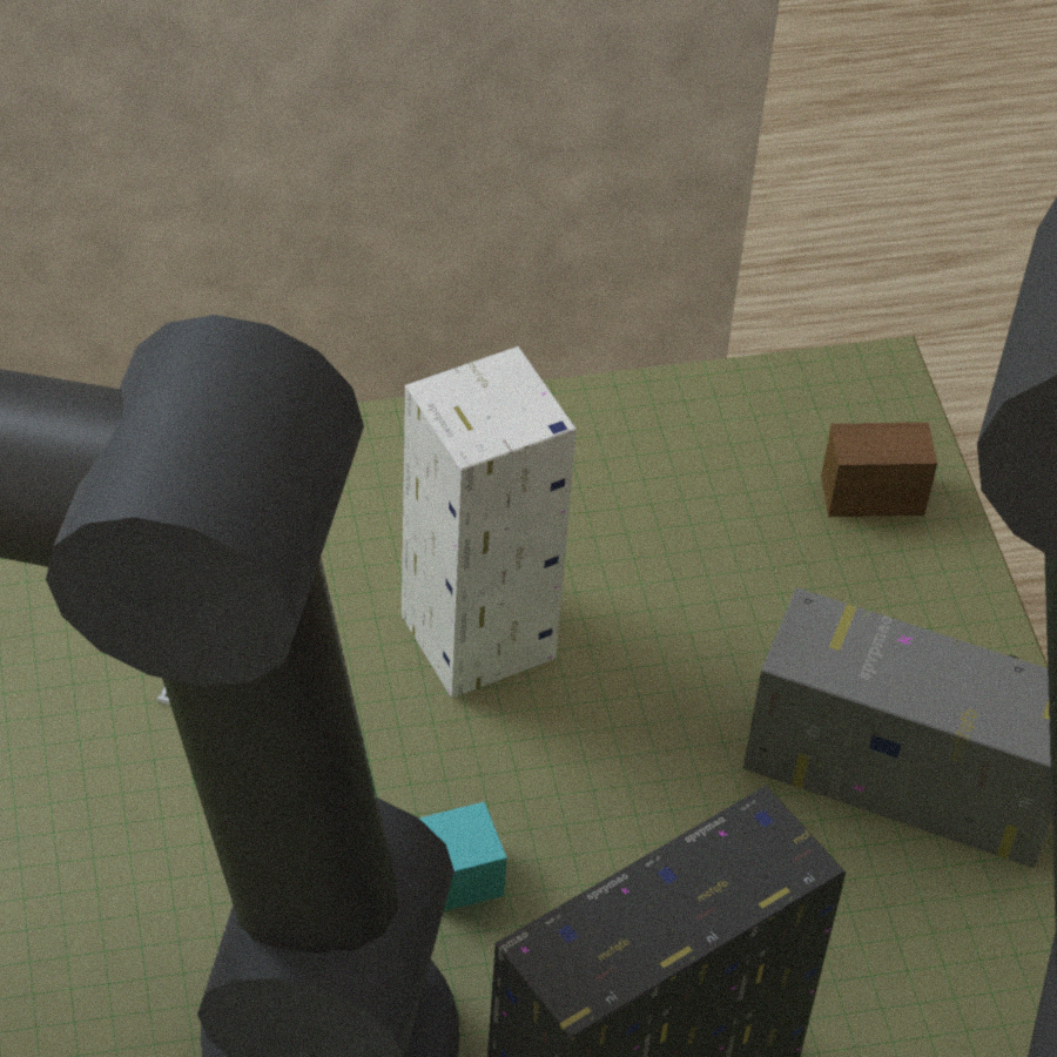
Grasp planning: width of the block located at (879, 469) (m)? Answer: approximately 0.07 meters
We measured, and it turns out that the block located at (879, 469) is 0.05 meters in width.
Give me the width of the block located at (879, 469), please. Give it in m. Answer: 0.05 meters
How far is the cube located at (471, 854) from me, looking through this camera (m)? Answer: approximately 1.09 meters
